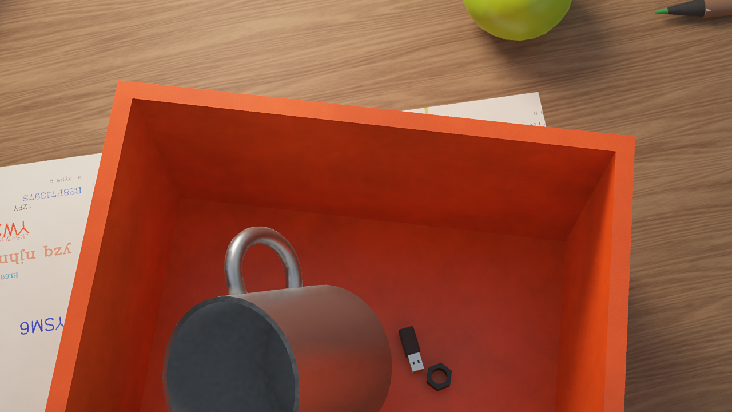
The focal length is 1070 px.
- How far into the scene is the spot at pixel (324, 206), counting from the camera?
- 75.7 centimetres
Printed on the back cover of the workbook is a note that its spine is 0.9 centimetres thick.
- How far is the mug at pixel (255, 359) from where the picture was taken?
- 65.3 centimetres
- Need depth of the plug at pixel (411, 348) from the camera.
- 72.7 centimetres
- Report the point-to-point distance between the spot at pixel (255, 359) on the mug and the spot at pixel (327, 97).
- 23.7 centimetres
